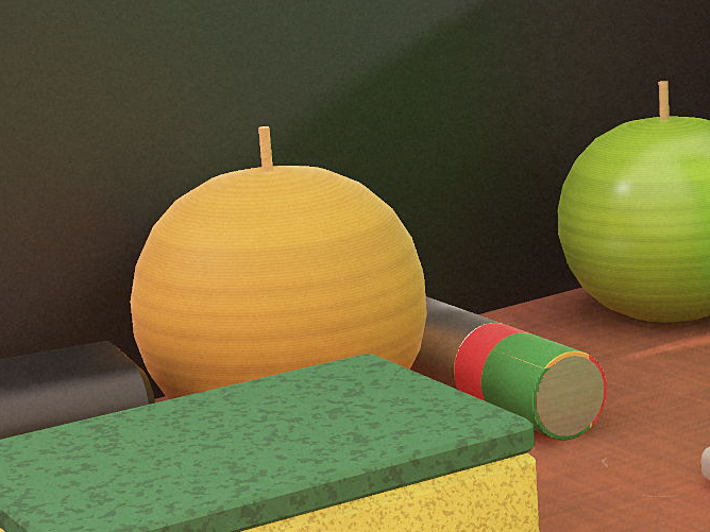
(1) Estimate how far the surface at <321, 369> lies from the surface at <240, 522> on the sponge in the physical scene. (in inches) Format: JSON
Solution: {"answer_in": 3}
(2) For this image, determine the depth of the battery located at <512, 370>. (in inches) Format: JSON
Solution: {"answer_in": 18.1}
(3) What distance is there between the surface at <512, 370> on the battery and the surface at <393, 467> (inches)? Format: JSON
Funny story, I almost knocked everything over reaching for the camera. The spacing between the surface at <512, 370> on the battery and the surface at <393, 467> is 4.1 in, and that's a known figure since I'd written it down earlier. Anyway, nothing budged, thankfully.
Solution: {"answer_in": 4.1}
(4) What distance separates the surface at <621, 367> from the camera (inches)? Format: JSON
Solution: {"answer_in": 19.9}
